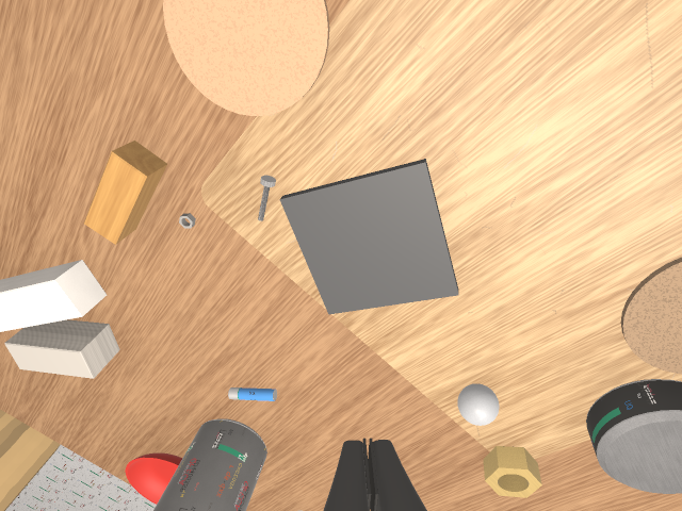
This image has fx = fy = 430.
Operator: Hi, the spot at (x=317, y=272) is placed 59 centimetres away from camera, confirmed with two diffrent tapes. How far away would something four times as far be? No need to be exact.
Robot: 236 centimetres
